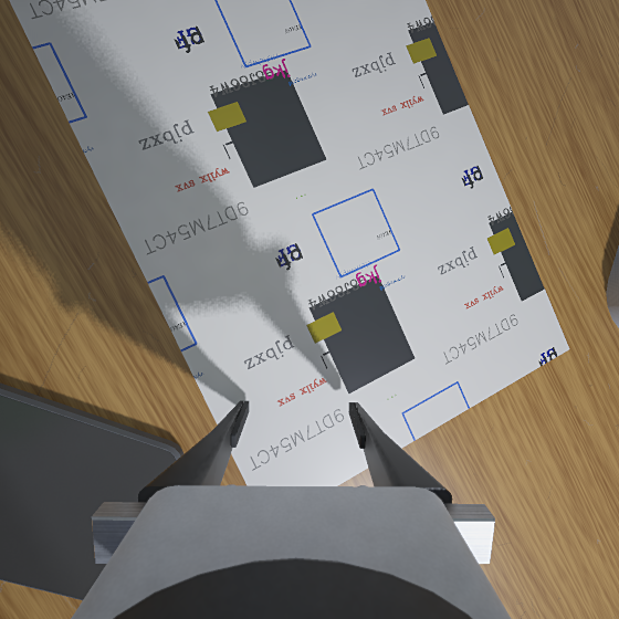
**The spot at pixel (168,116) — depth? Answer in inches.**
6.2 inches

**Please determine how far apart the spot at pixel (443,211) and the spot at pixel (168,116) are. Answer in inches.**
6.2 inches

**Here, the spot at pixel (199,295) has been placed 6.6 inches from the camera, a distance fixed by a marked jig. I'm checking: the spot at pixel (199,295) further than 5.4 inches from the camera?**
yes

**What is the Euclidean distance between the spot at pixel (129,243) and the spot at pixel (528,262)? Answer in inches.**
9.6 inches

